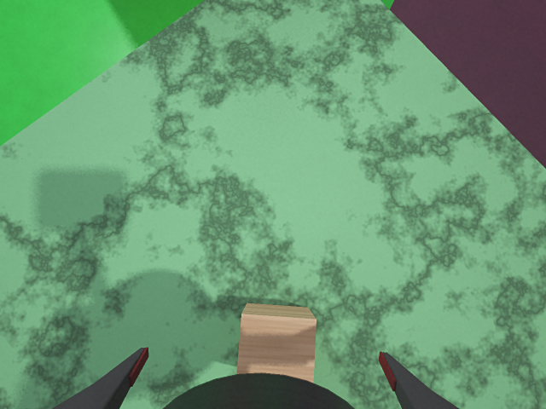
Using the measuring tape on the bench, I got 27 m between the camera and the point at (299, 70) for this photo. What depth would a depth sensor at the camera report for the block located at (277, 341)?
19.4 cm
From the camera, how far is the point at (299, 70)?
That 27 m doesn't fit this picture. I'd estimate 27 cm.
